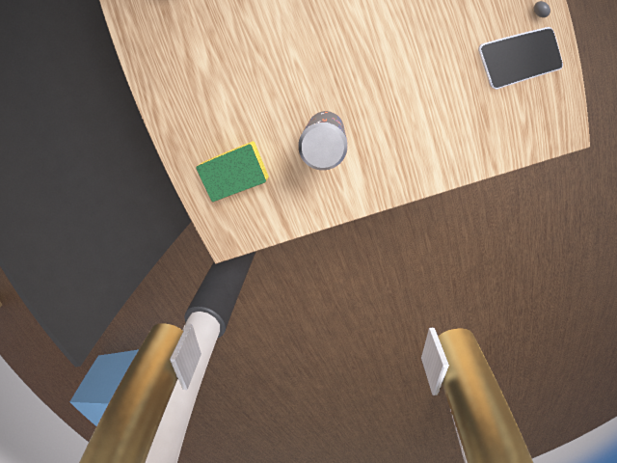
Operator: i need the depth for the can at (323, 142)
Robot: 0.332 m
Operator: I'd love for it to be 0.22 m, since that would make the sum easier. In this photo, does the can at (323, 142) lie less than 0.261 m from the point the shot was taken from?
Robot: no
